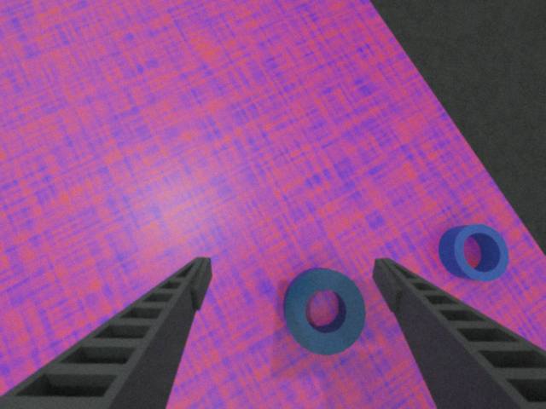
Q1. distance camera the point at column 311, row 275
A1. 0.202 meters

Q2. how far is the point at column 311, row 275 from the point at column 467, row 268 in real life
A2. 0.129 meters

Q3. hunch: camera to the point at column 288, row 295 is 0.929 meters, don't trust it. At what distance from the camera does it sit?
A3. 0.199 meters

